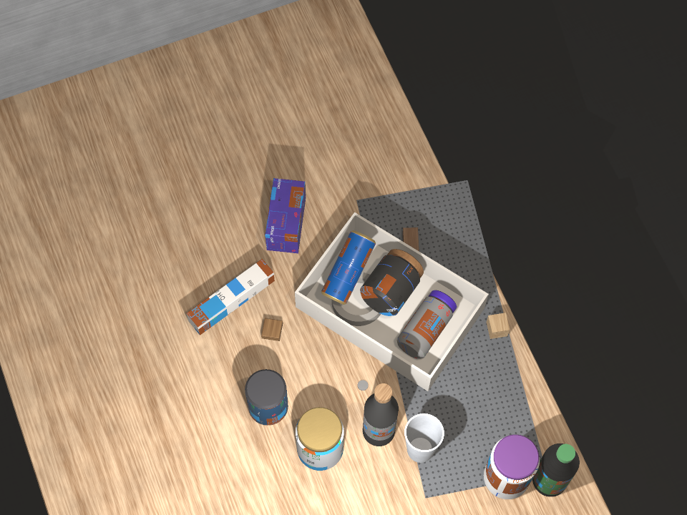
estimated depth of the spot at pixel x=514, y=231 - 327 cm
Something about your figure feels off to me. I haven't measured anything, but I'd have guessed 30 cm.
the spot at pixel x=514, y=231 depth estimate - 327 cm
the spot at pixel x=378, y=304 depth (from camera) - 245 cm
